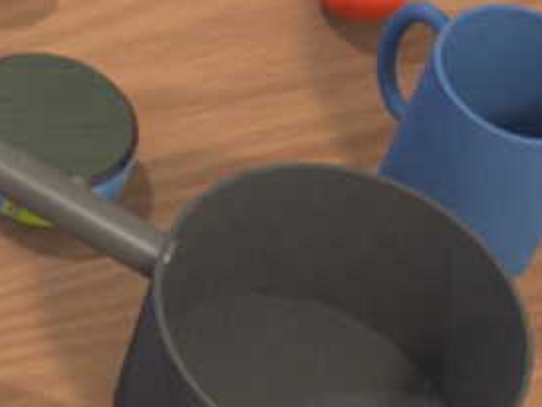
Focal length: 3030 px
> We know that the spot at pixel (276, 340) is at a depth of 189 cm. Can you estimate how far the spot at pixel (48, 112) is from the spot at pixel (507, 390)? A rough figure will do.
34 cm
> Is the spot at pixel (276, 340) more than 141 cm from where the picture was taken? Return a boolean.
true
